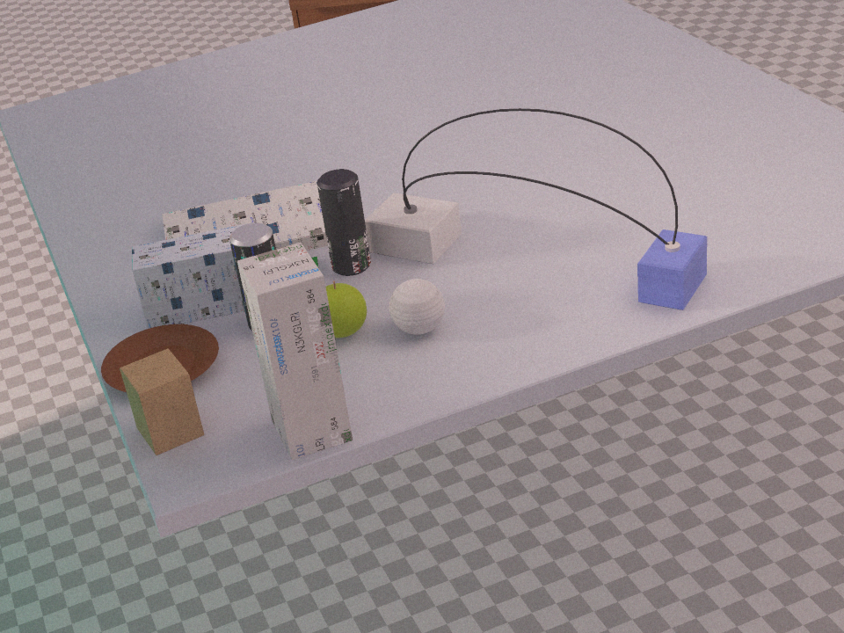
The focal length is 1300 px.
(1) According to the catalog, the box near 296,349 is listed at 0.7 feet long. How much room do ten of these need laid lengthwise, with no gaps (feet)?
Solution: 7 feet.
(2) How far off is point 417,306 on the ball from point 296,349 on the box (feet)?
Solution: Roughly 0.7 feet.
